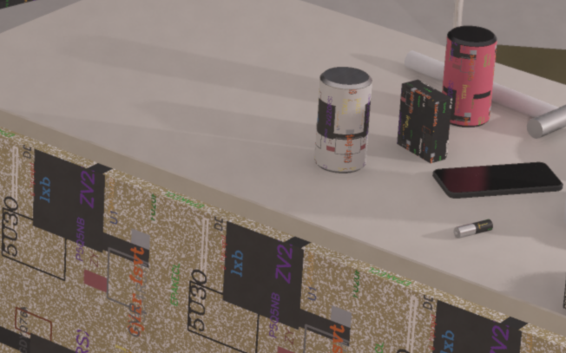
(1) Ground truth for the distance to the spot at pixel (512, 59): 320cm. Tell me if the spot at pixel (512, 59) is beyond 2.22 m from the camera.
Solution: yes
